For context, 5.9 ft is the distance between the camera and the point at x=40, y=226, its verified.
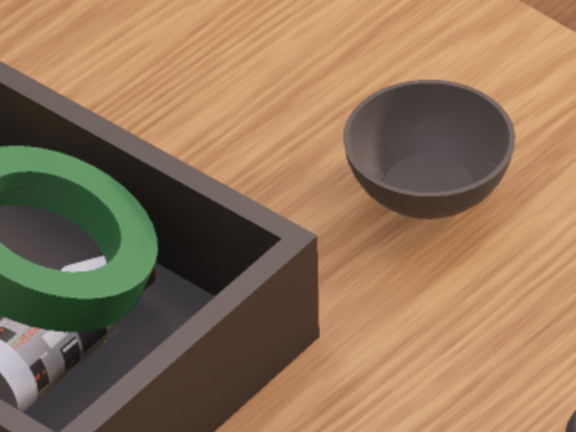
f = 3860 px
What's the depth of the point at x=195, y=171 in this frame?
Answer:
5.7 ft
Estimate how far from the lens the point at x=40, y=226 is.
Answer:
5.9 ft
